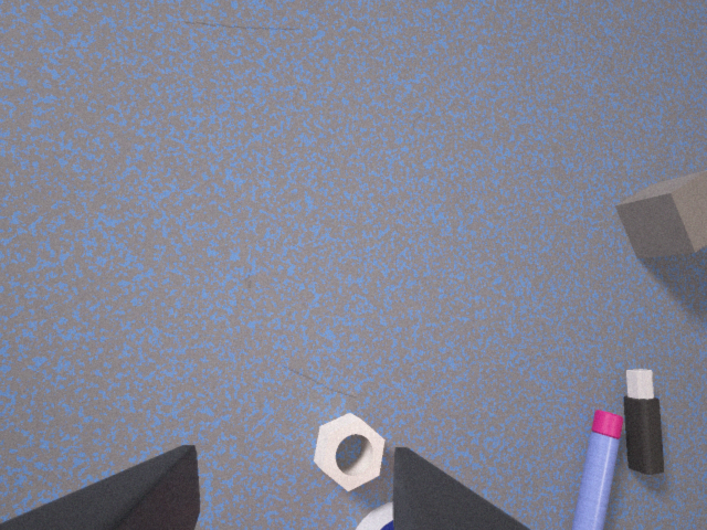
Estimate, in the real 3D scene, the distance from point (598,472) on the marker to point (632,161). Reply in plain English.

Point (598,472) on the marker and point (632,161) are 180 mm apart.

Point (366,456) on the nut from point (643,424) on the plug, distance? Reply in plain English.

The Euclidean distance from point (366,456) on the nut to point (643,424) on the plug measures 159 mm.

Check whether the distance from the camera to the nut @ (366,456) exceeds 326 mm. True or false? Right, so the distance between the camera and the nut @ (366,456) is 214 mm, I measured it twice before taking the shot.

false

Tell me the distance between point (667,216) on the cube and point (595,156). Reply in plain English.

Point (667,216) on the cube and point (595,156) are 52 mm apart.

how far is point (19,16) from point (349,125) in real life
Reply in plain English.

A string stretched from point (349,125) to point (19,16) would measure 137 mm.

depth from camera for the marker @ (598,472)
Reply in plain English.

The range from the camera to the marker @ (598,472) is 252 mm.

